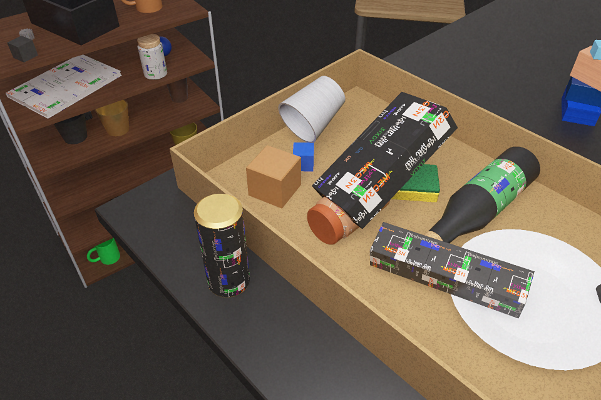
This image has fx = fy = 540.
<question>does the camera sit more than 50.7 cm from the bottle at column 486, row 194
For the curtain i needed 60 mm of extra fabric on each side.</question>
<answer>Yes</answer>
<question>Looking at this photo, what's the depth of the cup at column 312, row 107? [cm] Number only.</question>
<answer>77.8</answer>
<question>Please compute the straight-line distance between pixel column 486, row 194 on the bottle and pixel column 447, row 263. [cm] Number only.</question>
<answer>14.1</answer>
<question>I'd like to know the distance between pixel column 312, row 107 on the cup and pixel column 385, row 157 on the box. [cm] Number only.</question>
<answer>15.7</answer>
